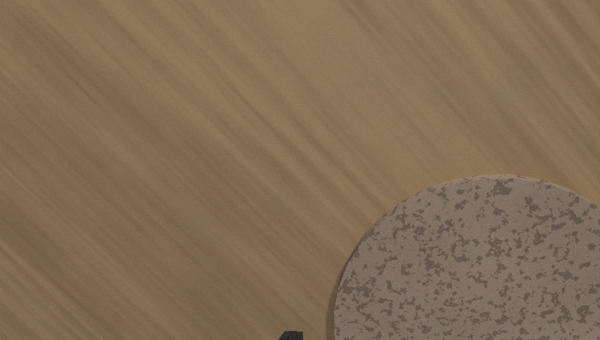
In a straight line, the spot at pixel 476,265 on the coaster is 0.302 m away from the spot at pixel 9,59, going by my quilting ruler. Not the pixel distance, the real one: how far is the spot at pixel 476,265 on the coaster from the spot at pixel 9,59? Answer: 0.302 m
